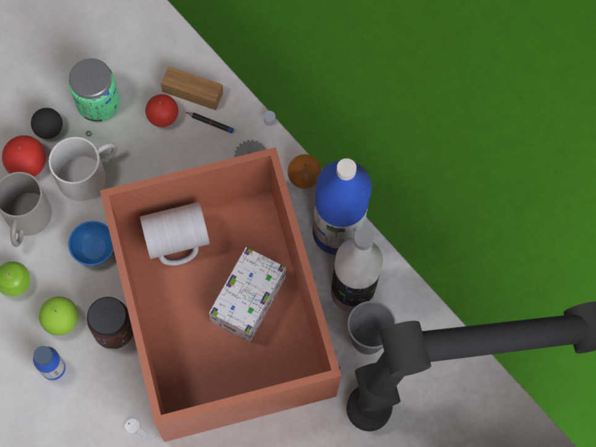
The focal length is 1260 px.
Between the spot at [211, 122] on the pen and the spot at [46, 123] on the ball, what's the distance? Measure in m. 0.29 m
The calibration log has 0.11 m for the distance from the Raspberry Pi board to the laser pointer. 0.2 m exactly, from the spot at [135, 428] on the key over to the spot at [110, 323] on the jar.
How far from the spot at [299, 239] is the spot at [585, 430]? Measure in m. 1.1 m
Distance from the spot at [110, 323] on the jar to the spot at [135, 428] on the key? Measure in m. 0.2 m
